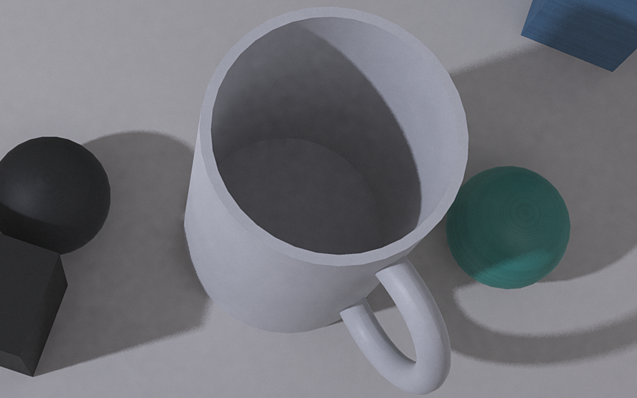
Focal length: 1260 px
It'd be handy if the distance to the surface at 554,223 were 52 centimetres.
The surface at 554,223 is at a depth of 41.9 centimetres.
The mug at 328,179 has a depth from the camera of 45 centimetres.
